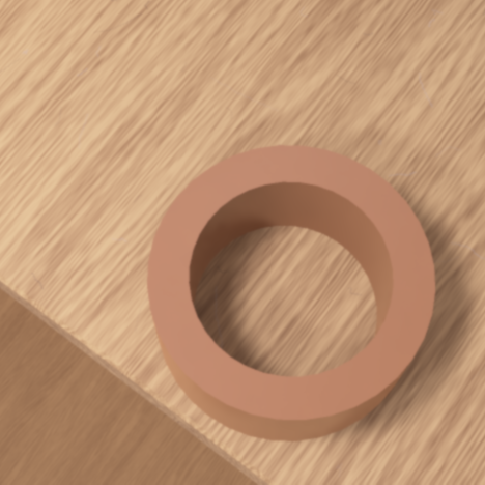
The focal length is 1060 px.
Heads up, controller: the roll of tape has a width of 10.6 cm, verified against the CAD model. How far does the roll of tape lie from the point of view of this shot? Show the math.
Physical size = 10.6 cm (given)
Endpoints: (167, 211), (405, 369)
Size in the image = sqrt((405 - 167)**2 + (369 - 211)**2) = 286 px
Depth = focal length * physical size / size in the image = 1060 * 10.6 / 286 = 39.3 cm
